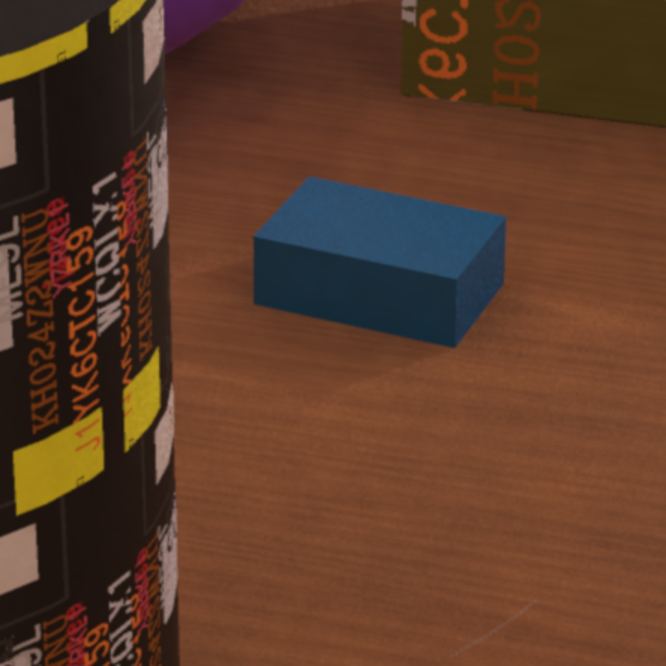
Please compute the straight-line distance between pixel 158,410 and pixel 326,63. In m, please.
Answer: ~0.308 m
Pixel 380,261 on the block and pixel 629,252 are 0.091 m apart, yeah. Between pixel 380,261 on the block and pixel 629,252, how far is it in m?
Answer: It comes to 0.091 m.
